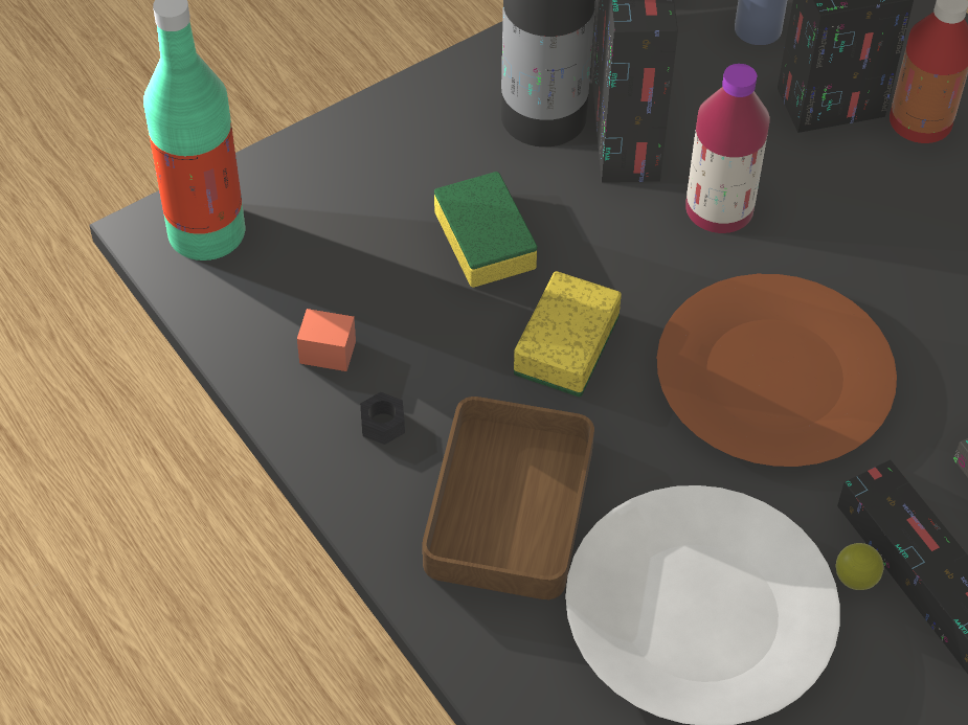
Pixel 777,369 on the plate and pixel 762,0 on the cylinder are 0.43 m apart.
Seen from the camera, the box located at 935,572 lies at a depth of 1.66 m.
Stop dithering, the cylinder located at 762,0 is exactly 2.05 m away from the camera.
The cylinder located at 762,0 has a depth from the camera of 2.05 m.
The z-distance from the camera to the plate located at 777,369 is 1.84 m.
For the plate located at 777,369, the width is 0.22 m.
